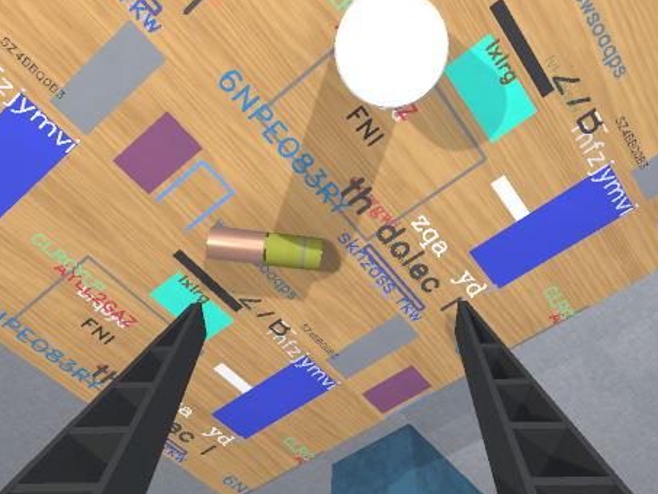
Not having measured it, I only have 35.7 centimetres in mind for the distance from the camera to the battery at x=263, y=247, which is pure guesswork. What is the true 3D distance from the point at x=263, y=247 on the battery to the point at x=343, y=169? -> 6.9 centimetres.
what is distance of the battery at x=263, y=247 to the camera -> 29.5 centimetres.
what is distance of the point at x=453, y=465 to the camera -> 169.8 centimetres.
